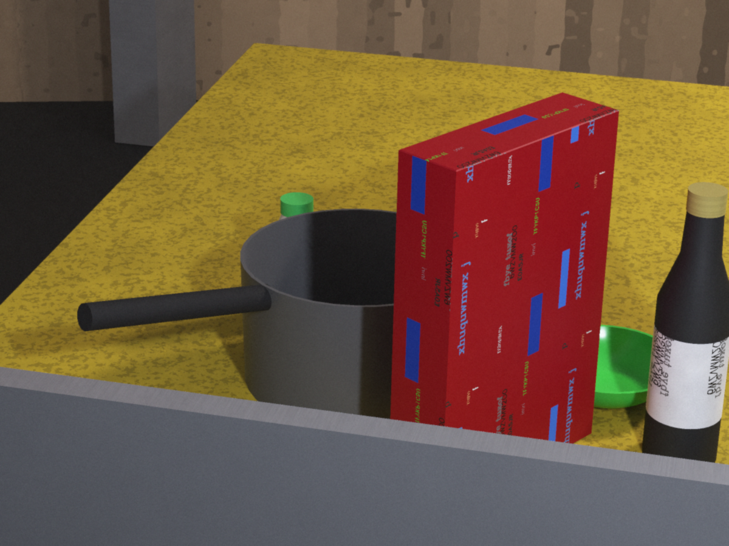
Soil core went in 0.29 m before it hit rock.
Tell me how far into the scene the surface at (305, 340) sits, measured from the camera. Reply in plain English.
Roughly 1.43 m from the viewpoint.
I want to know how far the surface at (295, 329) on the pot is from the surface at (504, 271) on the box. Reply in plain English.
approx 0.21 m
